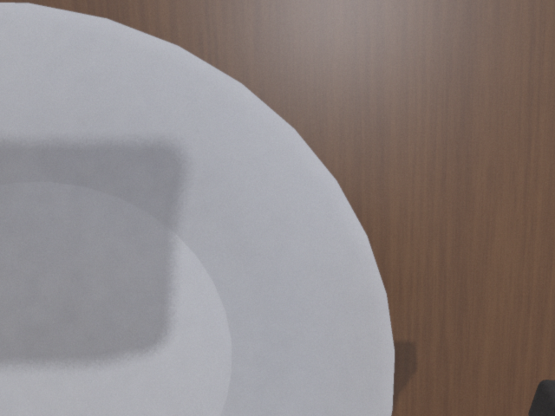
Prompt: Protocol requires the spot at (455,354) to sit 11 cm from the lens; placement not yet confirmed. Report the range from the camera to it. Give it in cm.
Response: 13.8 cm.

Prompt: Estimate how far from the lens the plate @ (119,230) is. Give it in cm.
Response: 11.6 cm.

